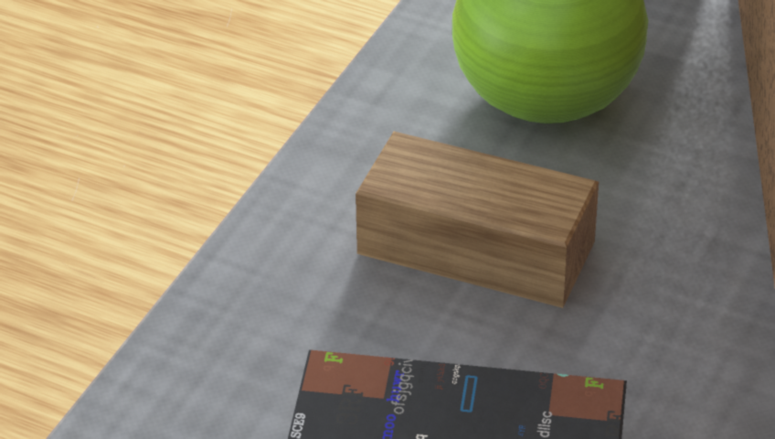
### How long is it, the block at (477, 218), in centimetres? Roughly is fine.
about 7 cm

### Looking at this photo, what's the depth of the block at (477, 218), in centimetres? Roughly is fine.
about 65 cm

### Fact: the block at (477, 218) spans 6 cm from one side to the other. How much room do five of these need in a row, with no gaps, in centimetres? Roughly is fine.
30 cm

